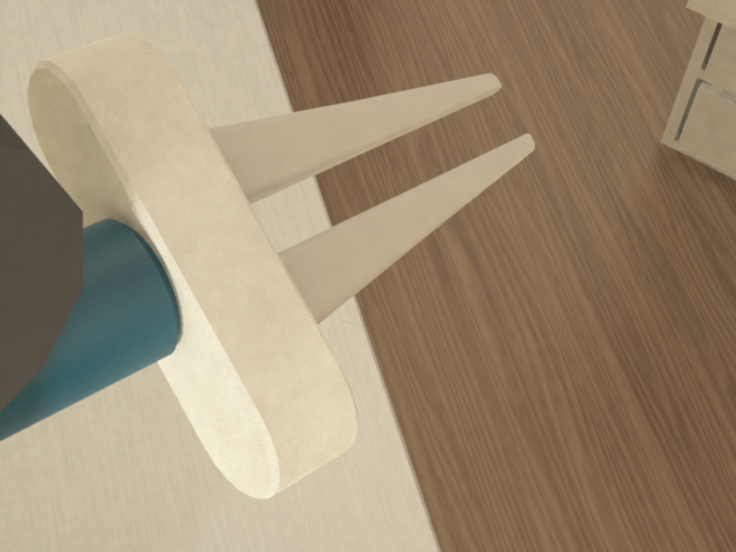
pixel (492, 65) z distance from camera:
185.5 centimetres.
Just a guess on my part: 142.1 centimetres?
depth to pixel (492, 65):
185.5 centimetres.
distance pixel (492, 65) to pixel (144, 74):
156.4 centimetres.
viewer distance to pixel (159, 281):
32.4 centimetres.
